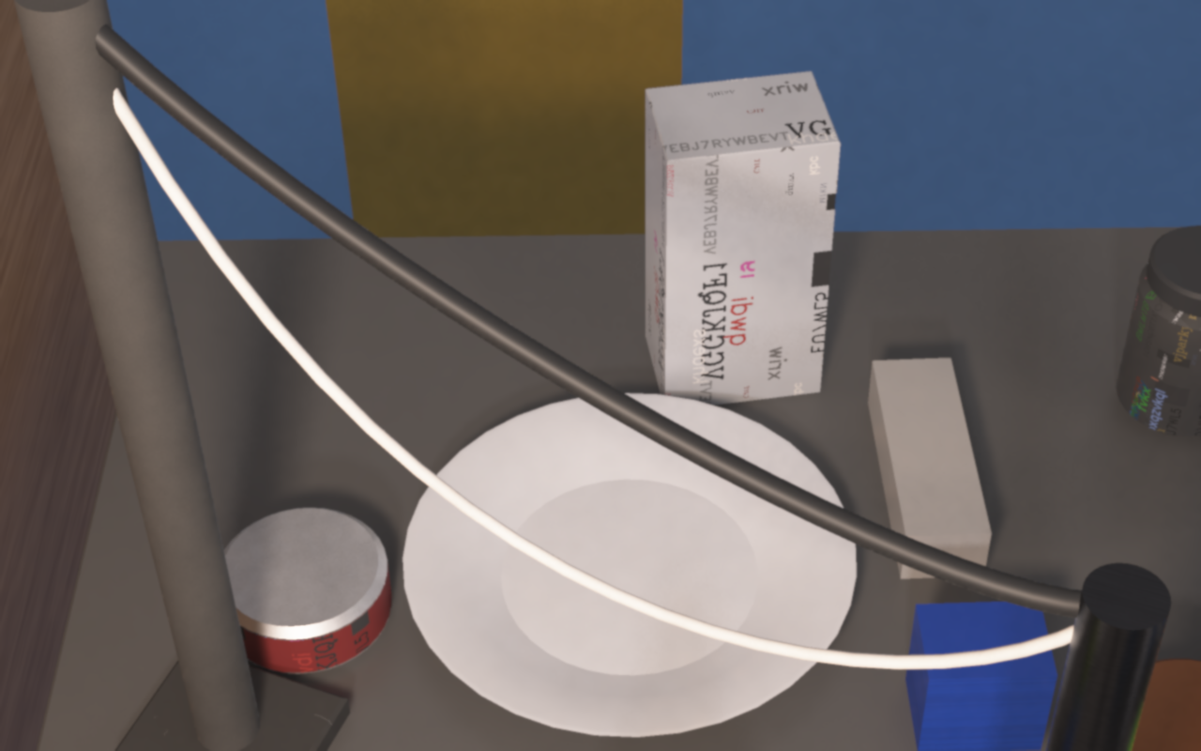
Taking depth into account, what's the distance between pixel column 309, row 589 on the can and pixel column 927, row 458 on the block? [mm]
322
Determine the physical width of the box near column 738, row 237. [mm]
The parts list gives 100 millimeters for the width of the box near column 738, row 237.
100
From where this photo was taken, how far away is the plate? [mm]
1064
